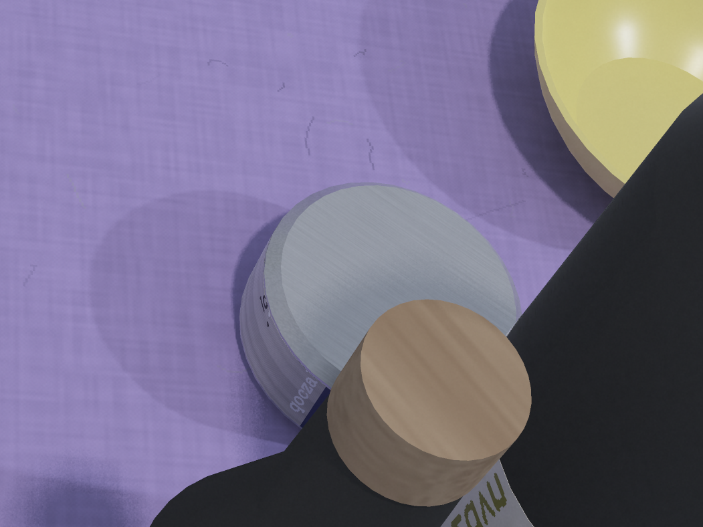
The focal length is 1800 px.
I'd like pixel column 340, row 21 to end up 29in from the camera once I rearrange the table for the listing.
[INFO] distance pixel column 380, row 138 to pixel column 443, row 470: 13.8in
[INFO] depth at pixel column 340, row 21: 25.8in
